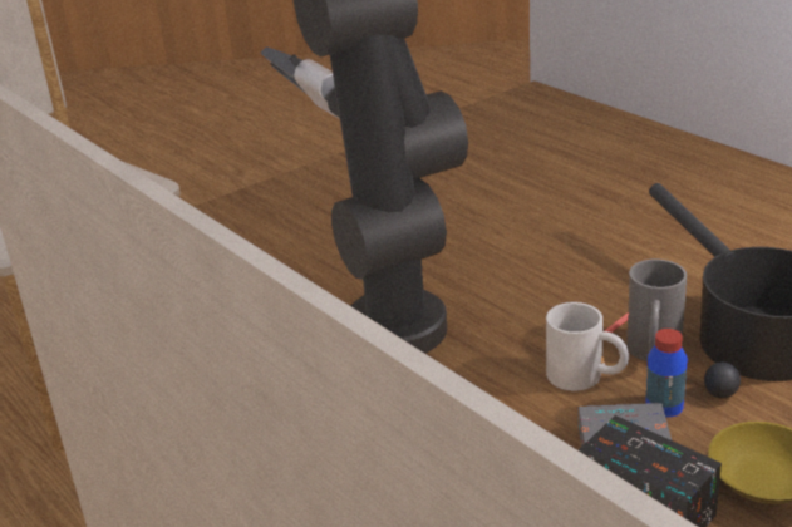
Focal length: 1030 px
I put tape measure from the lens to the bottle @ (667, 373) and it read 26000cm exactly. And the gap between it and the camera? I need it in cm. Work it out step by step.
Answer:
26000cm can't be right, so I'll go by the picture.
True span ≈ 4.3 cm
Edge pixels: (648, 372), (685, 374)
Span in the image = √((685 - 648)² + (374 - 372)²) = 37 px
Depth = focal length × true span / span in the image = 1030 × 4.3 / 37 = 119.7 cm
